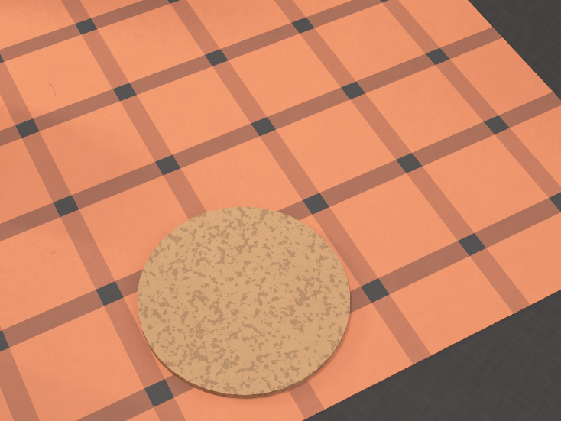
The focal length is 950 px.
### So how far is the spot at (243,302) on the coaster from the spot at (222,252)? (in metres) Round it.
0.03 m.

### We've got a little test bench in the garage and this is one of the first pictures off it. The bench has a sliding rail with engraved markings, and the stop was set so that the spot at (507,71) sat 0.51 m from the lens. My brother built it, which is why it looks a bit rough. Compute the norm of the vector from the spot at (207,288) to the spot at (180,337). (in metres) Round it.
0.03 m.

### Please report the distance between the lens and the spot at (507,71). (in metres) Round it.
0.51 m.

